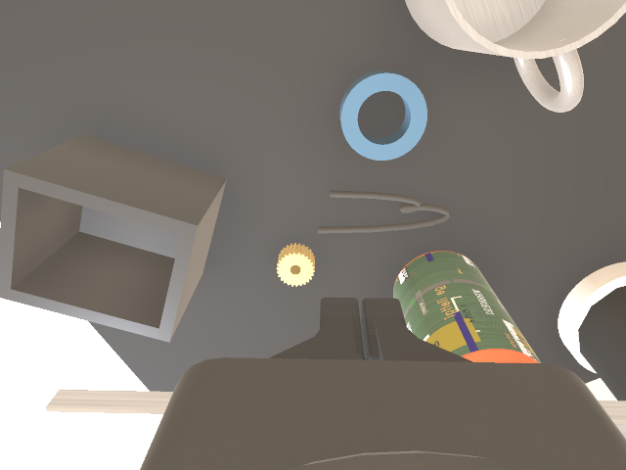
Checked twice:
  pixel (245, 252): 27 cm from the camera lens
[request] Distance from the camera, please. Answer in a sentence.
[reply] No need to estimate: it's 27 cm.
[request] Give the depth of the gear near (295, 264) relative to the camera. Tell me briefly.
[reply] 25.8 cm from the camera.
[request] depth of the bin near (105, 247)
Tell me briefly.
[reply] 25.7 cm.
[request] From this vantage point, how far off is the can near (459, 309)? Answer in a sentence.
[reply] It's 21 cm away.
